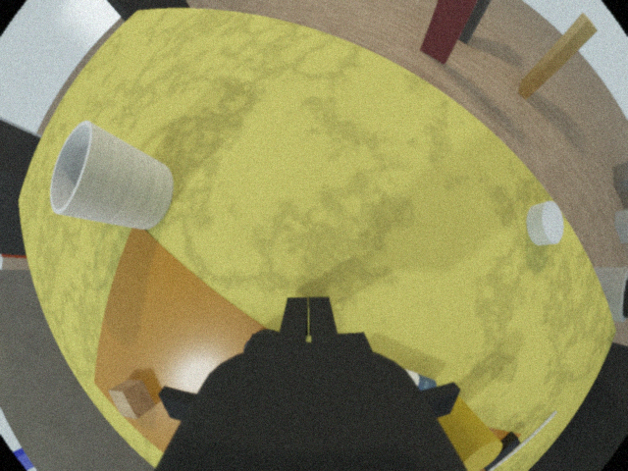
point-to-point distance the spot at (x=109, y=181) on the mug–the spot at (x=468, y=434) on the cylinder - 29.3 centimeters
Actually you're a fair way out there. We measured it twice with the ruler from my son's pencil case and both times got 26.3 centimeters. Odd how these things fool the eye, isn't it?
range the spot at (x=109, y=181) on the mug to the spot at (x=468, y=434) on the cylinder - 26.3 centimeters
